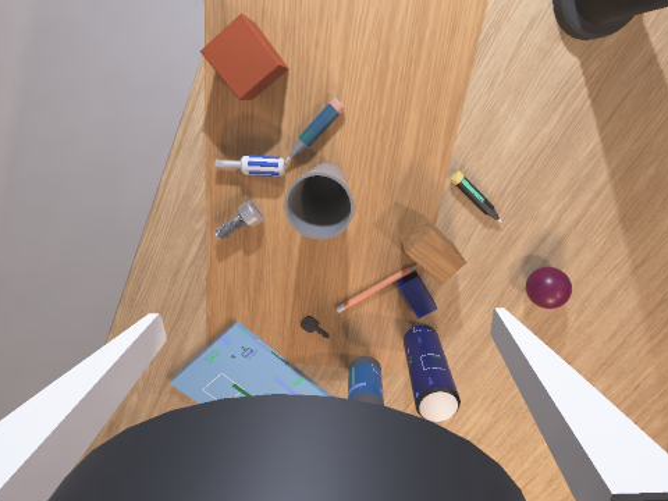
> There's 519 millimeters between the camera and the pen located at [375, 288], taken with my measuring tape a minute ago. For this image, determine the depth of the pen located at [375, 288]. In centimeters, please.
51.9
